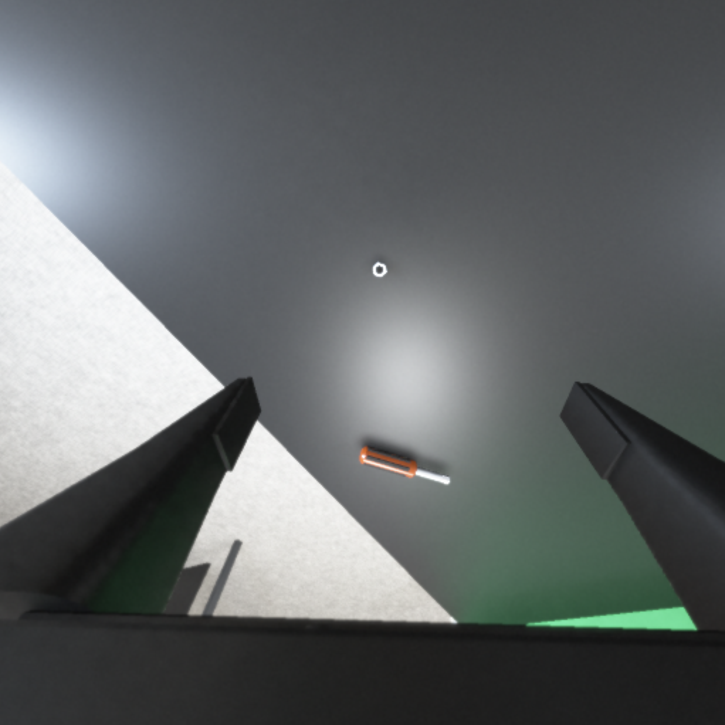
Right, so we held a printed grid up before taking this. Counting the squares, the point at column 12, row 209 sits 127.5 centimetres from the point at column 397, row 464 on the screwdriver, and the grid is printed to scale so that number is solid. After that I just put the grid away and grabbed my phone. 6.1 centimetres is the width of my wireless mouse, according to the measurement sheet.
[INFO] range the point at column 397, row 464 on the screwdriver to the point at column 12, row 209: 127.5 centimetres.
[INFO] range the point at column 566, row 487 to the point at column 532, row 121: 32.6 centimetres.
